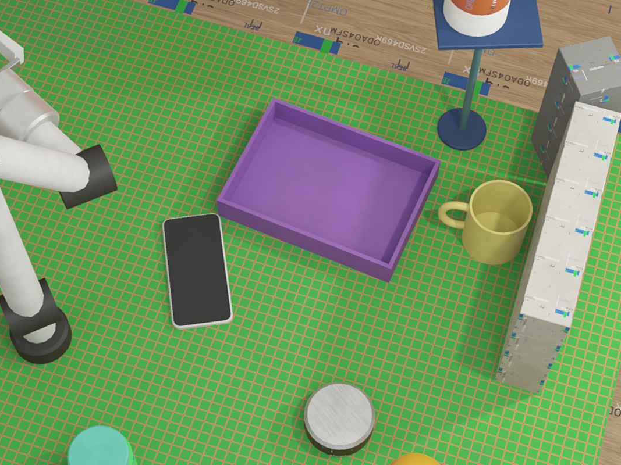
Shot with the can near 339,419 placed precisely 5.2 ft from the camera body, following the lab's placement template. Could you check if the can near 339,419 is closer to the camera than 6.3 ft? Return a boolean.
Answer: true
